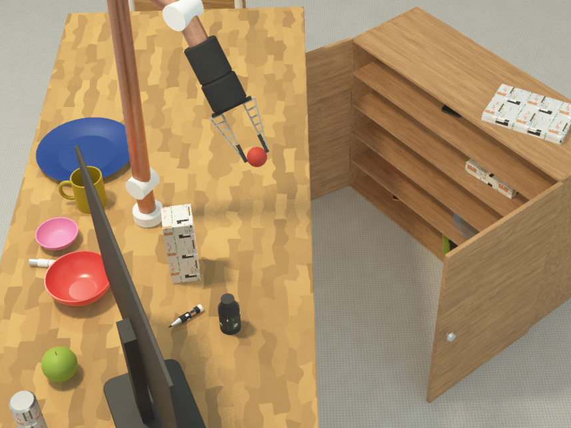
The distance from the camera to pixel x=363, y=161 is 3.5 m.
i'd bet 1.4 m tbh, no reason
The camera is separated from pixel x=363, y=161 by 3.5 m.
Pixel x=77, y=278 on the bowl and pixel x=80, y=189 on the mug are 0.2 m apart.
